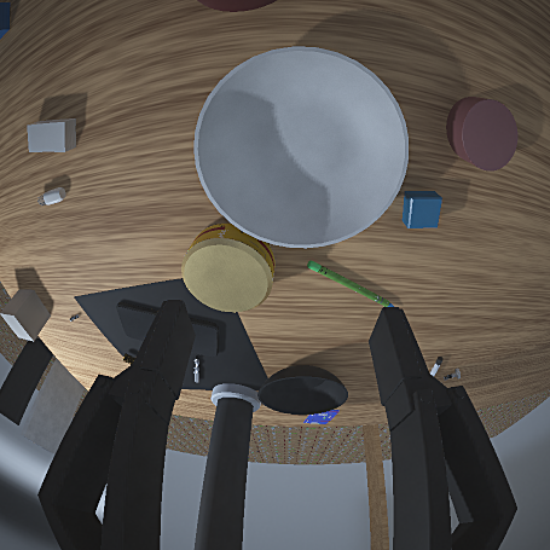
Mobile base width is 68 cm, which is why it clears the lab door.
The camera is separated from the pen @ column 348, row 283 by 26 cm.
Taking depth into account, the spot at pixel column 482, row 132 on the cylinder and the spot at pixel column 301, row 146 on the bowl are 14 cm apart.
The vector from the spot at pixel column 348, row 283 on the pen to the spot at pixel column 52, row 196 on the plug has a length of 33 cm.
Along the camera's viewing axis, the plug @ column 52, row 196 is 21 cm out.
